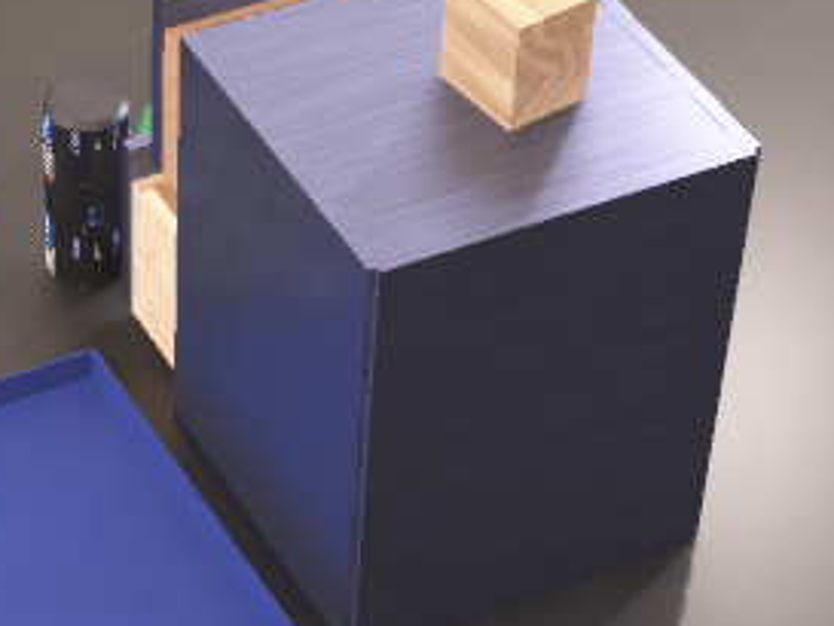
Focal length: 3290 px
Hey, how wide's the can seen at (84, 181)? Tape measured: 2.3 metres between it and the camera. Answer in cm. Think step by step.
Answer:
Depth = 230.0 cm, as given
Endpoints: (44, 183), (120, 183)
Size in pixels = 120 - 44 = 76 px
Actual size = depth * size in pixels / focal length = 230.0 * 76 / 3290 = 5.3 cm
